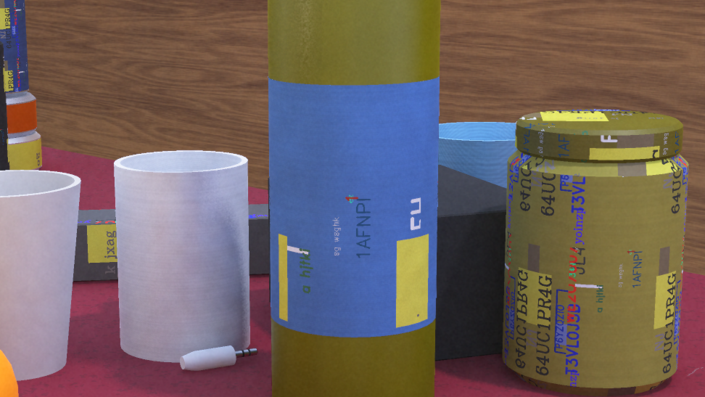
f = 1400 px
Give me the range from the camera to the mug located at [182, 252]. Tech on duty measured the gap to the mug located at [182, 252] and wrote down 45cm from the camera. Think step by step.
Depth ≈ 45.0 cm (as stated)
Answer: 45.0 cm
